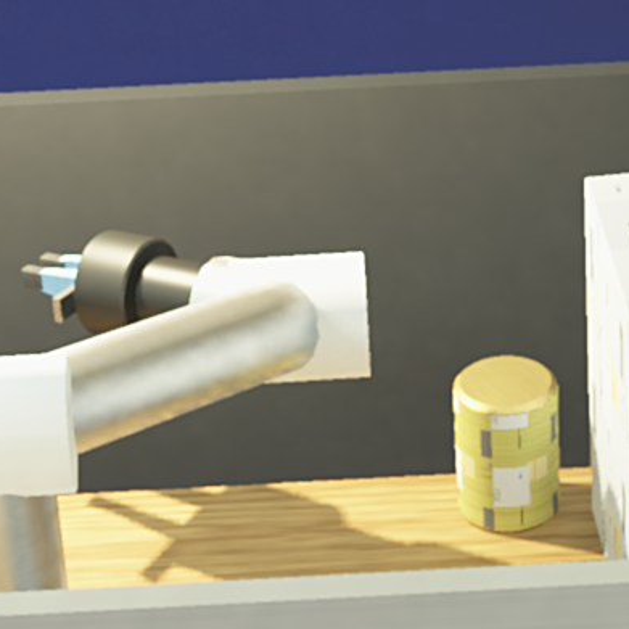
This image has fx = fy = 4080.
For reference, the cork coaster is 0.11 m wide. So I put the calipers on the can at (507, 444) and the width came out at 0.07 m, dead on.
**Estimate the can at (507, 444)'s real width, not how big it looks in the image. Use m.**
0.07 m.

